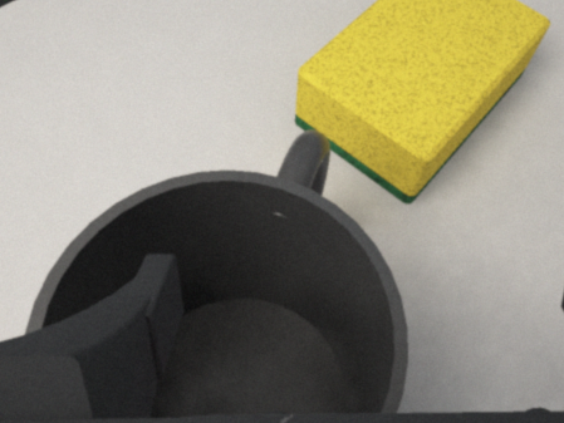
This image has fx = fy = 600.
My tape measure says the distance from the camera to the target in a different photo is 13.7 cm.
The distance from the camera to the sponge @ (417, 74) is 23 cm.
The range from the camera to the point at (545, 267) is 23.3 cm.
